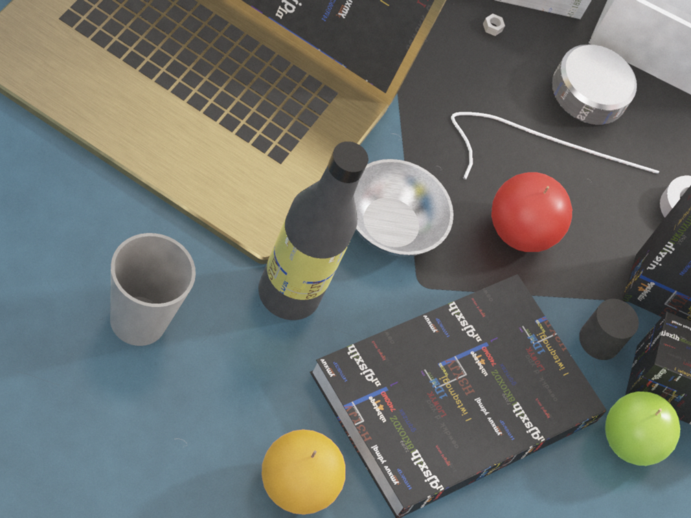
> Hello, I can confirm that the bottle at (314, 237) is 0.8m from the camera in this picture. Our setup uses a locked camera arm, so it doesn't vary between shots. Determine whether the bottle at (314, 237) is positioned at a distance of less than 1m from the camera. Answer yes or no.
Yes
